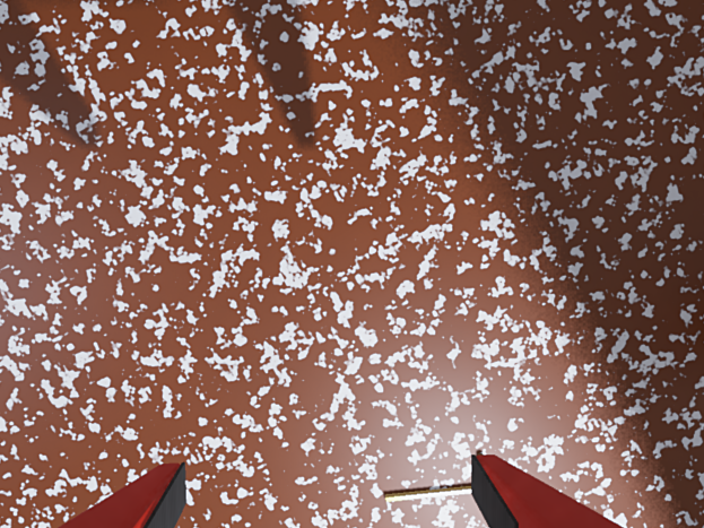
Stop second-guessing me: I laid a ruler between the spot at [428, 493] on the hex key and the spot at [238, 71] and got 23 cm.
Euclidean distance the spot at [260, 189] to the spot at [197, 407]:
11.5 cm
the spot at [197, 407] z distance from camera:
24.9 cm
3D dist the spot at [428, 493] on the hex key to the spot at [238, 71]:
23 cm
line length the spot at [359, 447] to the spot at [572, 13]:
23.8 cm
